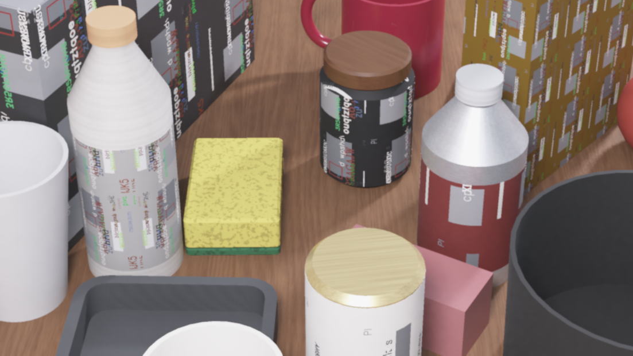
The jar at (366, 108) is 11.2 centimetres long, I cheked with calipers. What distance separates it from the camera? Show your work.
True size ≈ 11.2 cm (your figure)
Edge pixels: (367, 30), (367, 188)
Apparent size = 188 − 30 = 158 px
Focal length ≈ 1300 px
Distance = focal length × true size ÷ apparent size = 1300 × 11.2 ÷ 158 = 92.2 cm
